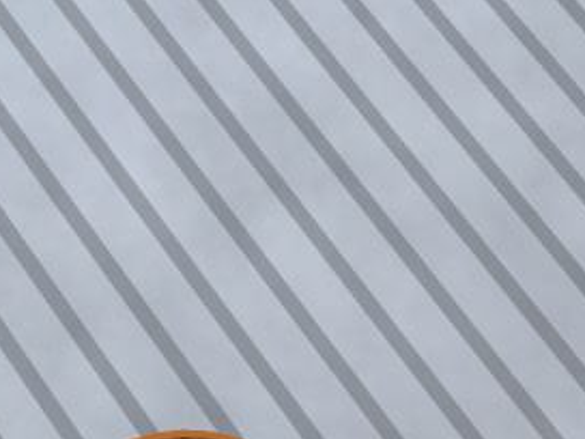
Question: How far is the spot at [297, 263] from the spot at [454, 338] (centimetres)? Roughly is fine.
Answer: 8 cm

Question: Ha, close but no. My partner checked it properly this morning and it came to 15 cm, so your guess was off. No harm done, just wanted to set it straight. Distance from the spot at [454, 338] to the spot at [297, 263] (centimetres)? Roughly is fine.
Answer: 15 cm

